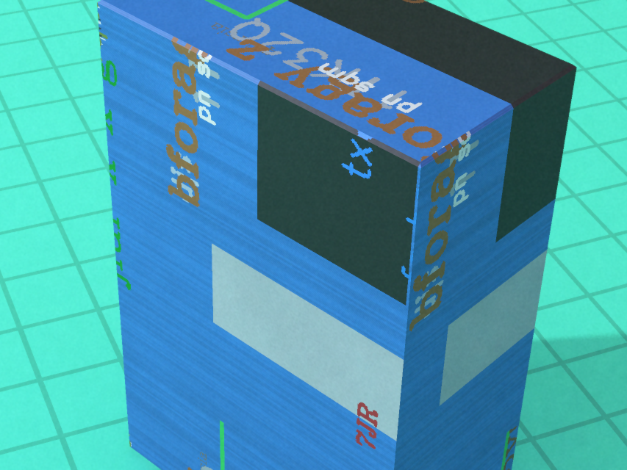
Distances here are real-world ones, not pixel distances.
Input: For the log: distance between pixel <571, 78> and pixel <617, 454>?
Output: 6.2 inches.
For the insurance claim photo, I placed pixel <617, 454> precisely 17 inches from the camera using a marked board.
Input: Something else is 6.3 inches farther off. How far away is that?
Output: 23.3 inches.
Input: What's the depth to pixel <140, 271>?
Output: 14.9 inches.
